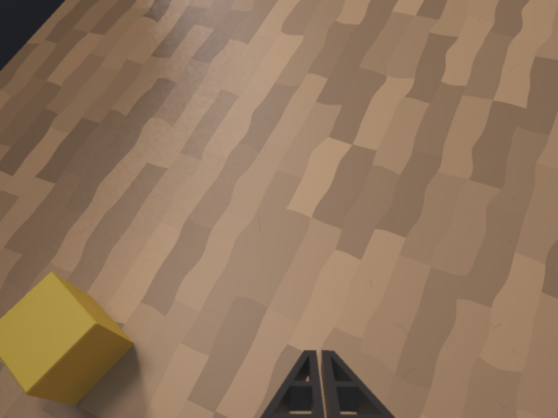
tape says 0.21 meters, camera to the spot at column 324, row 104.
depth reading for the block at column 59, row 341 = 0.15 meters.
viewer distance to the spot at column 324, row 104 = 0.21 meters.
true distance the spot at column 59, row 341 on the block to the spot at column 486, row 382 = 0.13 meters.
